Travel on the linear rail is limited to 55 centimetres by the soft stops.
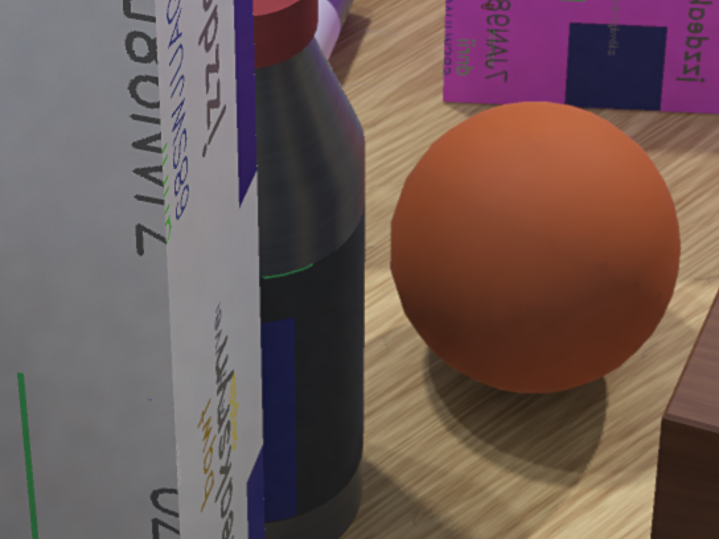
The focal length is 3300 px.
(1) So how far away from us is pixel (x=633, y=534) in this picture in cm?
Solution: 73.5 cm
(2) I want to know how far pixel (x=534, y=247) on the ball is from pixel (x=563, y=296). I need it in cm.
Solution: 1.3 cm
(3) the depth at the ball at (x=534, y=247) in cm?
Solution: 72.2 cm
